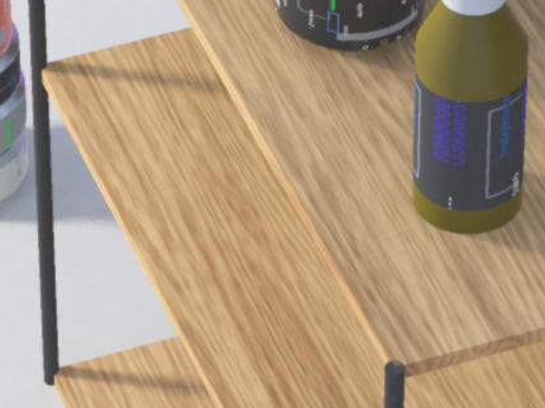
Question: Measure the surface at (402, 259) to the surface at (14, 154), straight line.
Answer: That's roughly 0.76 meters.

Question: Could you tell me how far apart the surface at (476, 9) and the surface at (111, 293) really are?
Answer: It comes to 0.79 meters.

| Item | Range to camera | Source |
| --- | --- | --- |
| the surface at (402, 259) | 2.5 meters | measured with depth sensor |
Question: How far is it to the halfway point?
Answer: That would be 1.25 meters.

